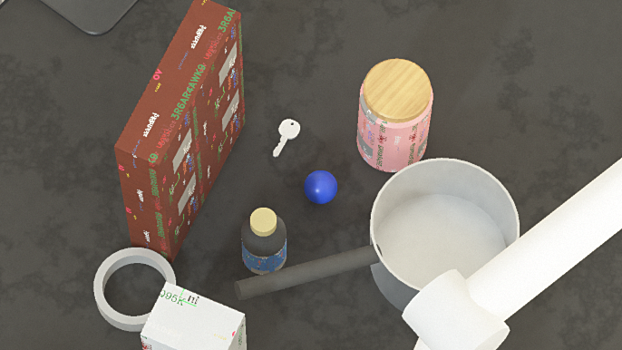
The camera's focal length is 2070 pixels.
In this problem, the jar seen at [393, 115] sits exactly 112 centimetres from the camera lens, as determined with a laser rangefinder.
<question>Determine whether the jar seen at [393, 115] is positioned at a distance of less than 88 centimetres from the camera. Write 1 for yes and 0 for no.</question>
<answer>0</answer>
